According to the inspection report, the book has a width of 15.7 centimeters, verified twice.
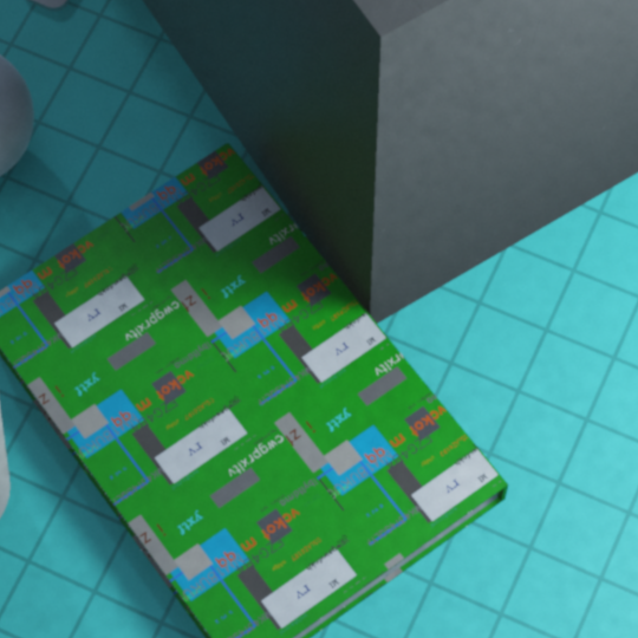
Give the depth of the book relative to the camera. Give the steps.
Actual size: about 15.7 cm (your figure)
Edge pixels: (106, 500), (365, 312)
Size in the image = sqrt((365 - 106)^2 + (500 - 312)^2) = 320 px
Focal length: about 2110 px
Depth = focal length * actual size / size in the image = 2110 * 15.7 / 320 = 103.5 cm
